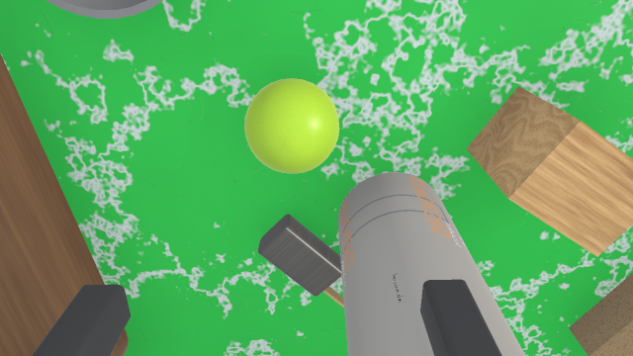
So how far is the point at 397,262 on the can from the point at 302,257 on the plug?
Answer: approx 79 mm
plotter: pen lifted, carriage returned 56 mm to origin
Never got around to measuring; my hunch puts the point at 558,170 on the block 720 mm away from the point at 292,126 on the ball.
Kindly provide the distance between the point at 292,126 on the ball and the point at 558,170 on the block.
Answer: Just about 98 mm.
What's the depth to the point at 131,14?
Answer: It's roughly 169 mm from the lens.
